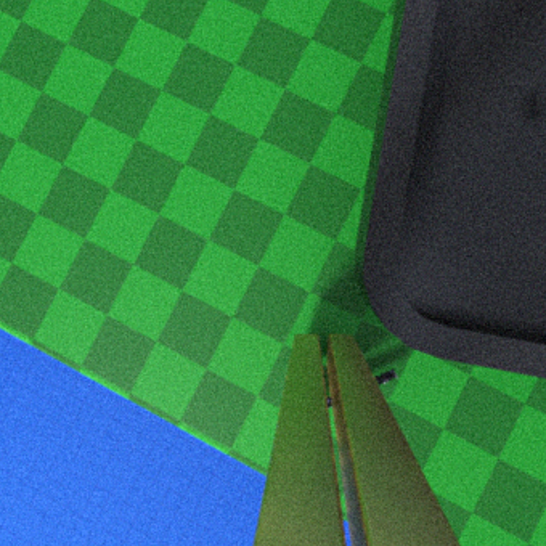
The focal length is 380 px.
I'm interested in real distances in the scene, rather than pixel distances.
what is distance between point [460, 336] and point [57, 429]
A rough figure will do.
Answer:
126 centimeters
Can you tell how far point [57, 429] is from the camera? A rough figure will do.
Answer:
112 centimeters
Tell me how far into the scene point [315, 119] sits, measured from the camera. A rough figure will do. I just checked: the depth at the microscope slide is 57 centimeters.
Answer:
10 centimeters
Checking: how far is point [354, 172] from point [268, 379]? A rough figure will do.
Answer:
6 centimeters
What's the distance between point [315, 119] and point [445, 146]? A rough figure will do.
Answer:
3 centimeters
